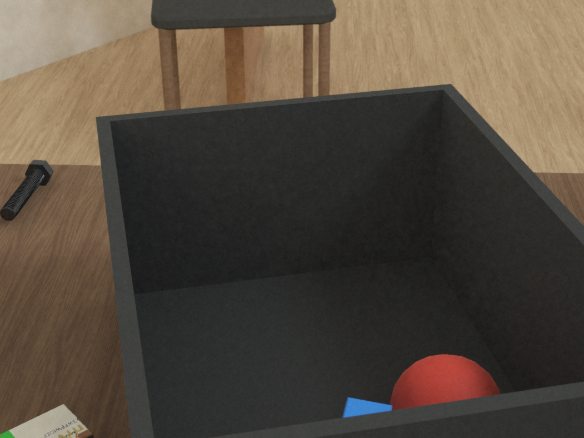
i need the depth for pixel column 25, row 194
about 100.5 cm
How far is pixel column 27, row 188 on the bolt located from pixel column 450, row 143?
about 44.3 cm
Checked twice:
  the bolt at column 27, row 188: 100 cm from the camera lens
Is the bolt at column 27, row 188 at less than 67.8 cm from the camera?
no
